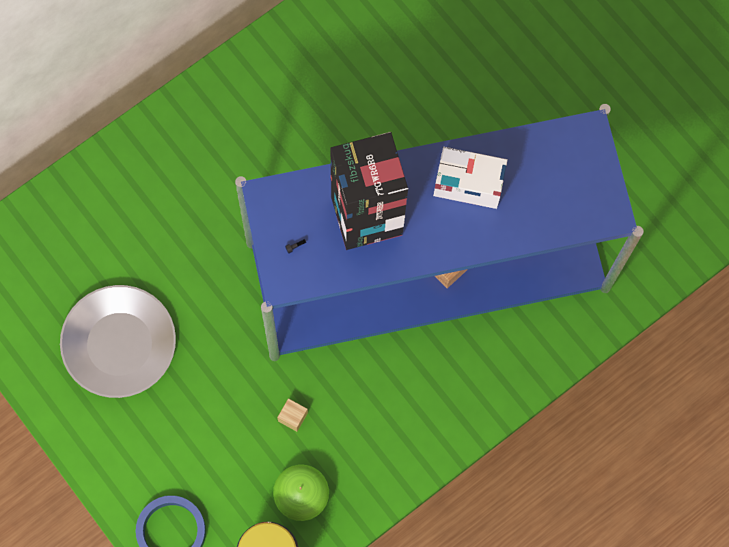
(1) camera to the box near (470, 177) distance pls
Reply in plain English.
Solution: The depth is 2.21 metres.
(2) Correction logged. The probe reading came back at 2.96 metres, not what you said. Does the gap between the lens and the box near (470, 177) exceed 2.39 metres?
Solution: Yes
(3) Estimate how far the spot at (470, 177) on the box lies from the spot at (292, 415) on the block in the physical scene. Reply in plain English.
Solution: It comes to 0.62 metres.
